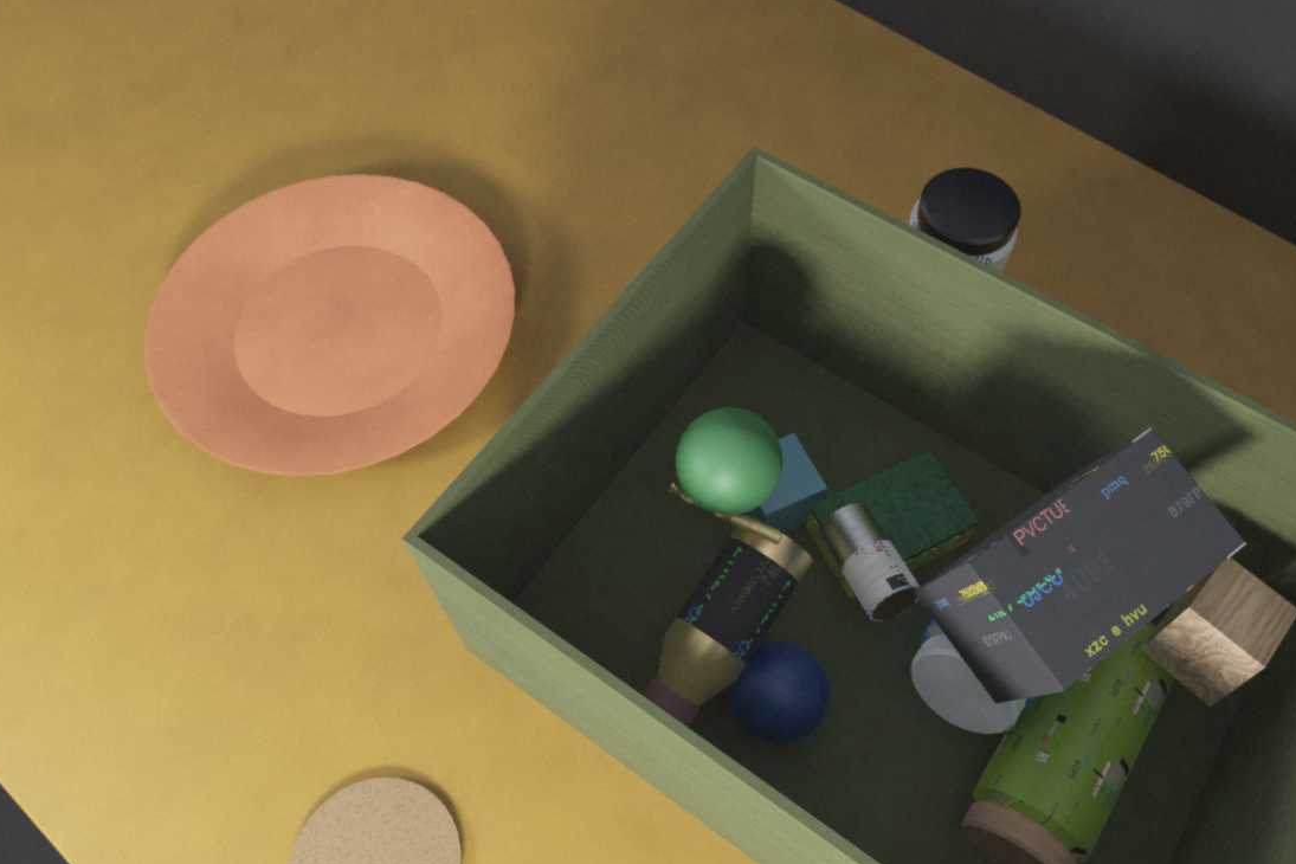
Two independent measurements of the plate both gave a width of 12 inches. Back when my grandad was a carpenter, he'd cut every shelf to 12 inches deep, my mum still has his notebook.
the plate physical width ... 12 inches
